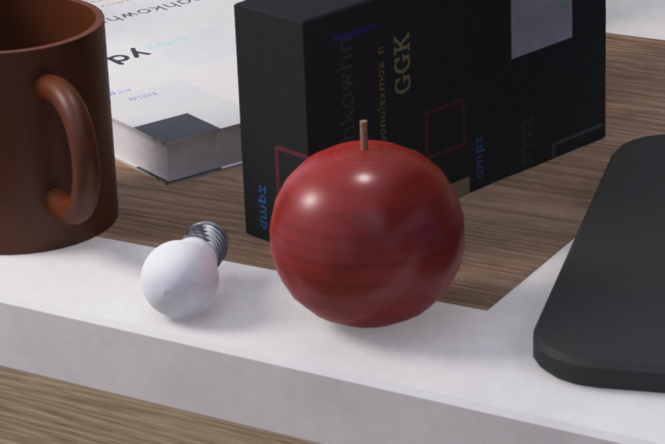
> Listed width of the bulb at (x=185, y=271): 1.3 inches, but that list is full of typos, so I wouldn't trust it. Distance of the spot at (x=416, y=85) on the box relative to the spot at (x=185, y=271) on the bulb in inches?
5.2
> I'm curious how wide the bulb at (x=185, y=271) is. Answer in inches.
1
